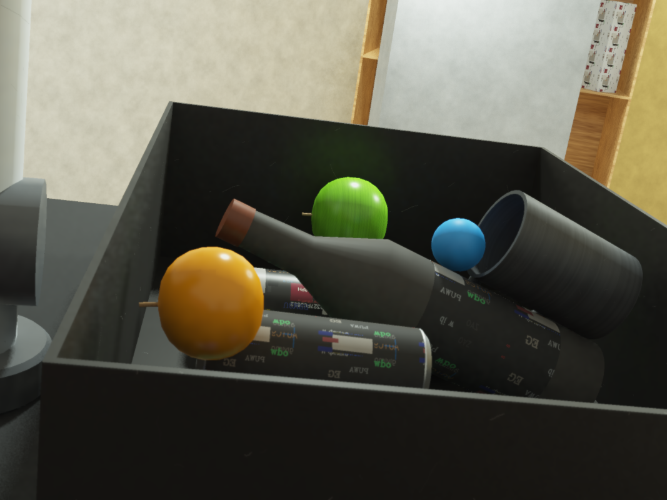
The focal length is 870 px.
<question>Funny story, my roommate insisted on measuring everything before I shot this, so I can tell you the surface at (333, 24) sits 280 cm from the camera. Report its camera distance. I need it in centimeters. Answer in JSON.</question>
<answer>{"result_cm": 280}</answer>
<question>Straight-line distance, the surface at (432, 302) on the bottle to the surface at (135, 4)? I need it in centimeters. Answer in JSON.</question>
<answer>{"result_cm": 215.8}</answer>
